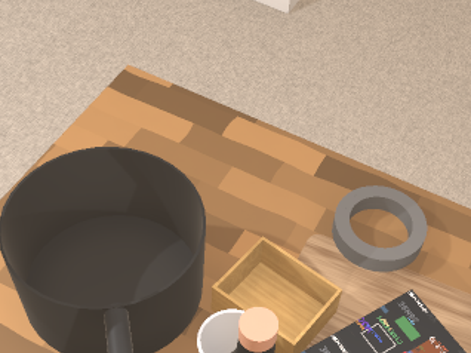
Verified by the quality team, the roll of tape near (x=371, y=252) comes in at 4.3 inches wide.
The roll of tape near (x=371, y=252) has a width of 4.3 inches.
